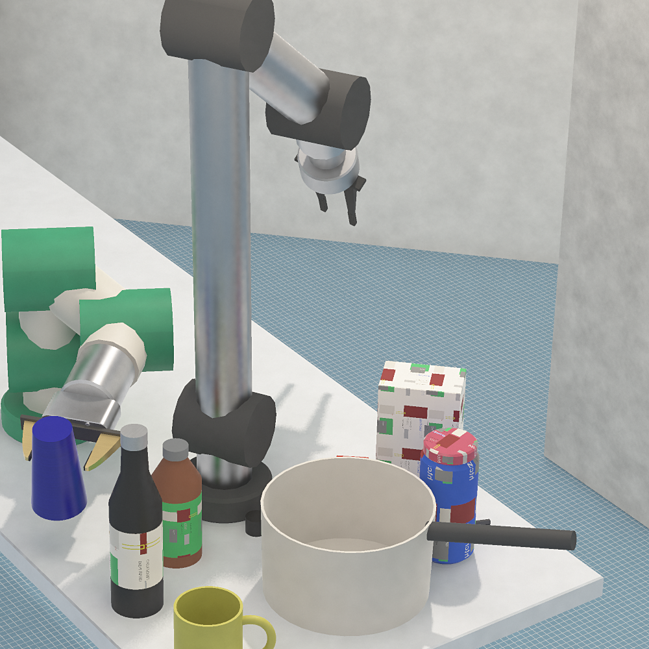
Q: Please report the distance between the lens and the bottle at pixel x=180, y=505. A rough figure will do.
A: 9 feet
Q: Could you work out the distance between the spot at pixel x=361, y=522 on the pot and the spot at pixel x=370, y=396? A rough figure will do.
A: 6 feet
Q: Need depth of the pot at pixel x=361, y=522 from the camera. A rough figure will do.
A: 9 feet
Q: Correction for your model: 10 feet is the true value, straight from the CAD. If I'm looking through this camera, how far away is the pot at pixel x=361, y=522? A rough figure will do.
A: 10 feet
